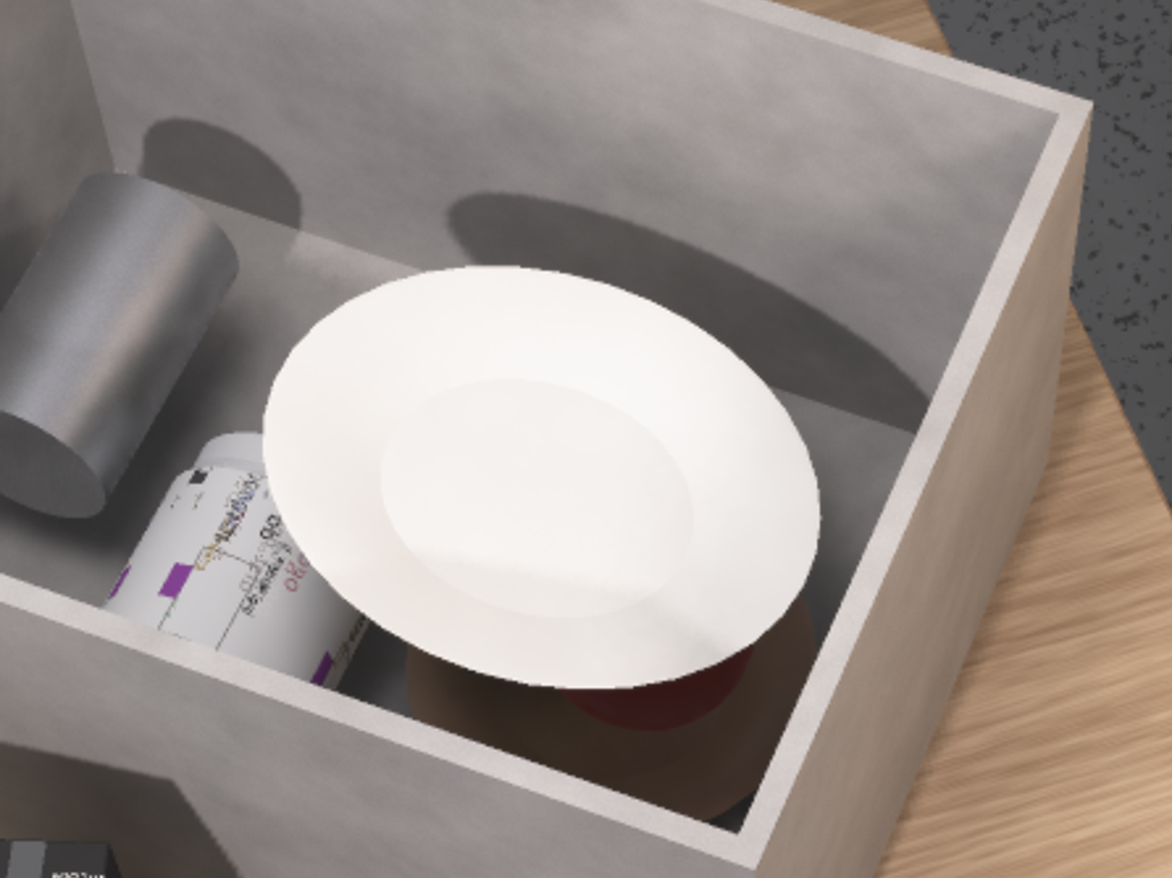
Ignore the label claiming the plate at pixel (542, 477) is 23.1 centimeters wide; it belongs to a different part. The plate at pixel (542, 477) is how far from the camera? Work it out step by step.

Real size ≈ 18.7 cm
Opposite edges: (277, 376), (804, 578)
Apparent size = √((804 - 277)² + (578 - 376)²) = 564 px
Focal length ≈ 3520 px
Depth = focal length · real size / apparent size = 3520 · 18.7 / 564 = 116.7 cm
